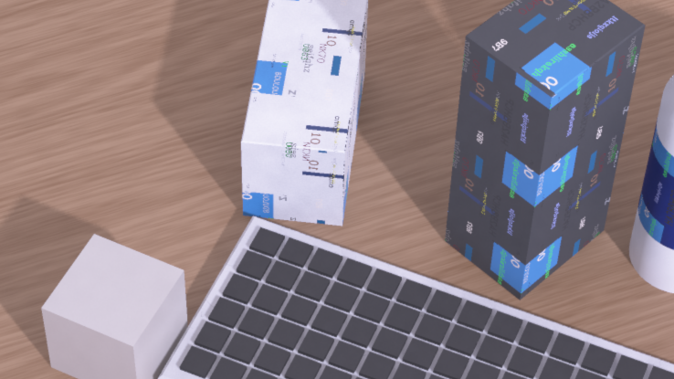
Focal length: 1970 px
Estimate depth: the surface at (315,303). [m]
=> 1.151 m
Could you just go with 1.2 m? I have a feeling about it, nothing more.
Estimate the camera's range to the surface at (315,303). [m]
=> 1.151 m
